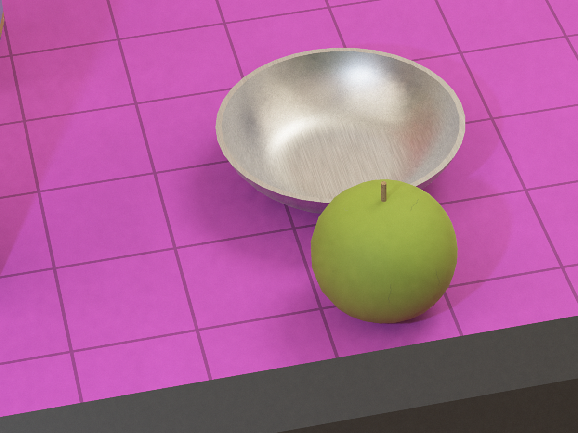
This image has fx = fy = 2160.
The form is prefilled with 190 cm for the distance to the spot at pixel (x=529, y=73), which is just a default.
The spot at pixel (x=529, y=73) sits 116 cm from the camera.
